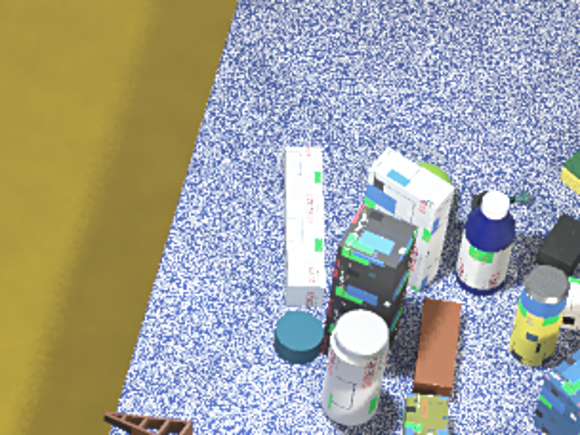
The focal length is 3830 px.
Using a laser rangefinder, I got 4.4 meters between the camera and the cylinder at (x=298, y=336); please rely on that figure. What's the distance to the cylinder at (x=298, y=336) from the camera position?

4.4 meters

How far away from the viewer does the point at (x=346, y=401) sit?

4.3 meters

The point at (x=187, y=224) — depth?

4.5 meters

